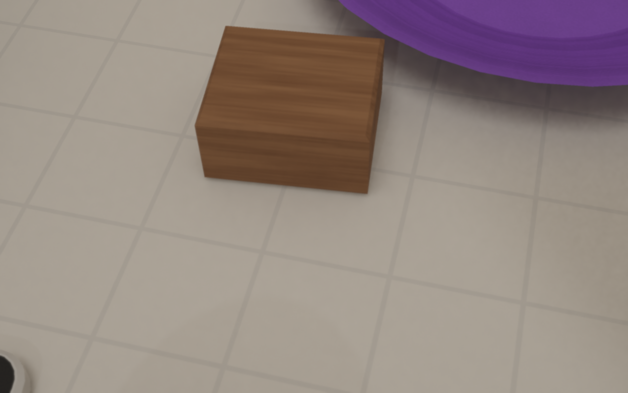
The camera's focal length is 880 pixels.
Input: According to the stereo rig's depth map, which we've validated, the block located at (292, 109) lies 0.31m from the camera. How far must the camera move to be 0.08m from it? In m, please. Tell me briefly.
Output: Going by the figure you gave, it's 0.23m.
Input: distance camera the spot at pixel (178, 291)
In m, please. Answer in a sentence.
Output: Measured from the camera, the spot at pixel (178, 291) is 0.303m away.
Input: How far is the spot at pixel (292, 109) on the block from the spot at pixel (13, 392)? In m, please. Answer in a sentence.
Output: Between the spot at pixel (292, 109) on the block and the spot at pixel (13, 392), the distance is 0.131m.
